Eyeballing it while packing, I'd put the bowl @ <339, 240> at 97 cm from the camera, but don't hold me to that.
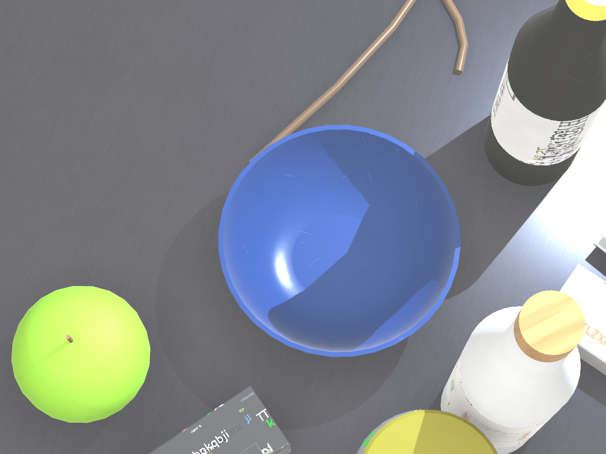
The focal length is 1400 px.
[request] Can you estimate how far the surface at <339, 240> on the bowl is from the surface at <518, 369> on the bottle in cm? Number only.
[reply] 23
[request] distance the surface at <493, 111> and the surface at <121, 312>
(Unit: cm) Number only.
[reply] 26
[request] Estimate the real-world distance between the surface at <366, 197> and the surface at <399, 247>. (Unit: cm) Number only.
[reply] 4
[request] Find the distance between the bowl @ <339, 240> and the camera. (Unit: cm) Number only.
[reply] 88
